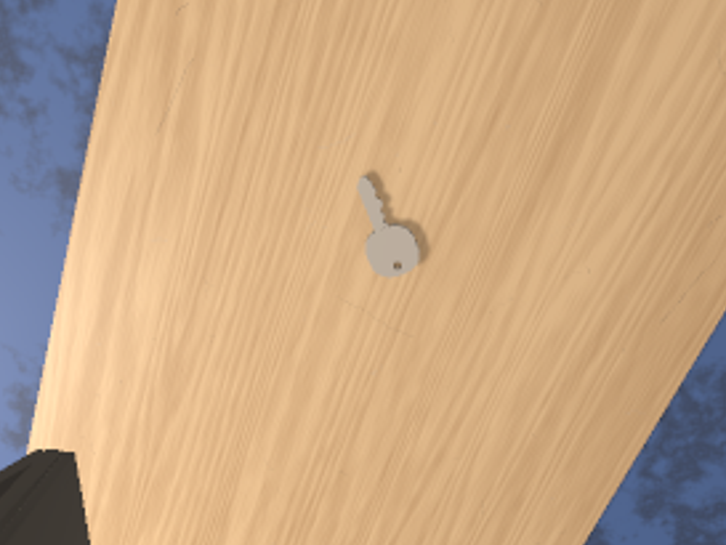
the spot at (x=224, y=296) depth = 36.7 cm
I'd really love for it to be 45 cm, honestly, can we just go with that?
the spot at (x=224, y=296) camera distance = 36.7 cm
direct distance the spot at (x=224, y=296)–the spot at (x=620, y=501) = 22.4 cm
